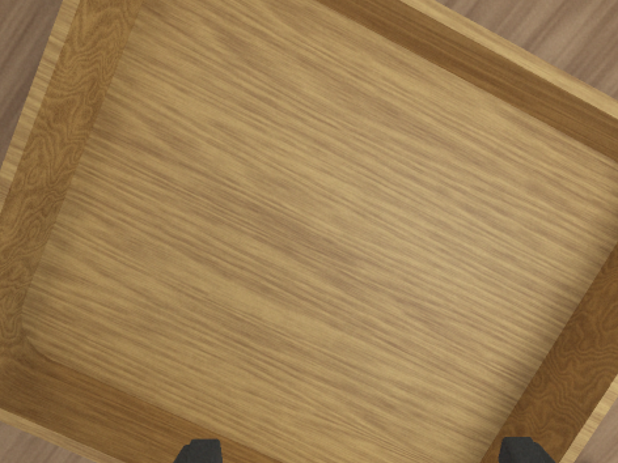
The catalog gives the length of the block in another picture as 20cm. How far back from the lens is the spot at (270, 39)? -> 23.3cm.
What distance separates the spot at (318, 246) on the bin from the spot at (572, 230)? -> 13.4cm.
